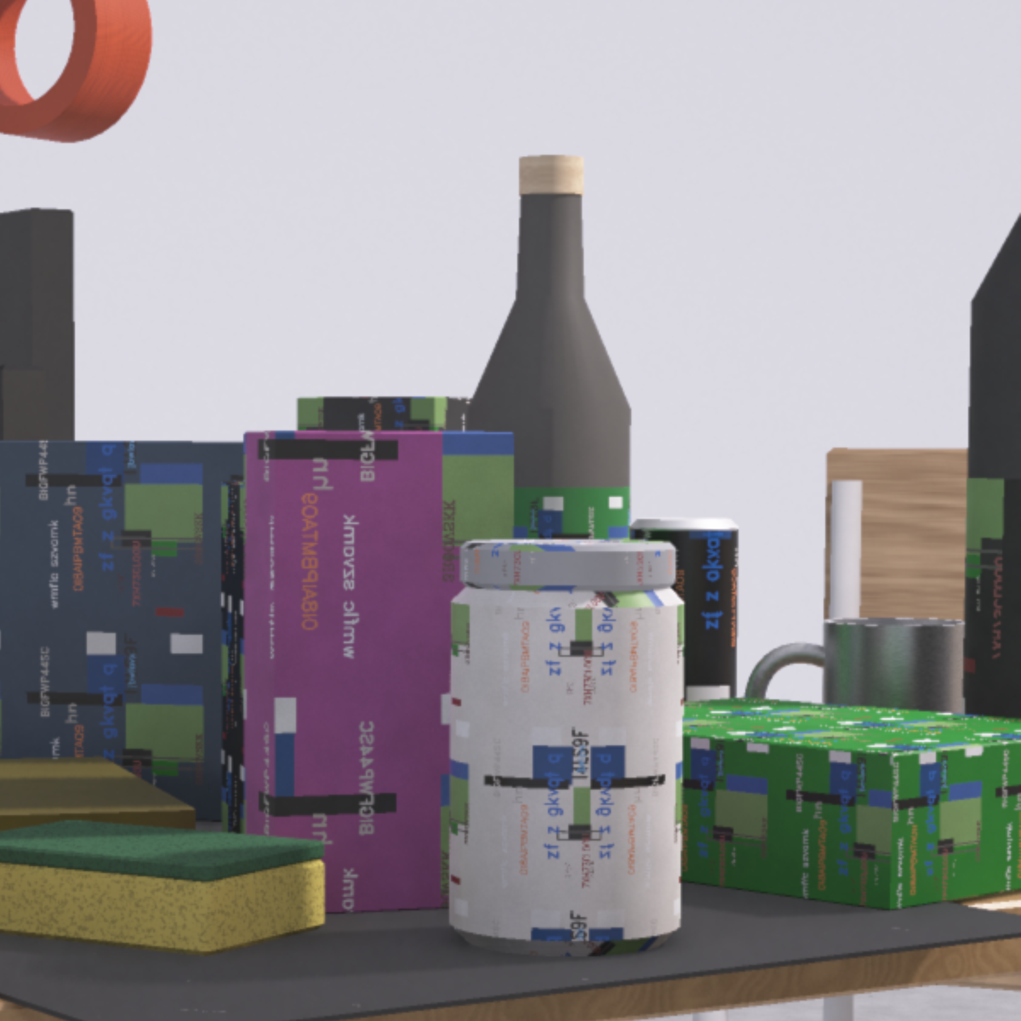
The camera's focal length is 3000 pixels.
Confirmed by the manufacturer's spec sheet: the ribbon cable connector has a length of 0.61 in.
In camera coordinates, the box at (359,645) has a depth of 42 in.
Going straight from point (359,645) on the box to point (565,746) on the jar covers 5 in.
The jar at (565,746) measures 3 in across.
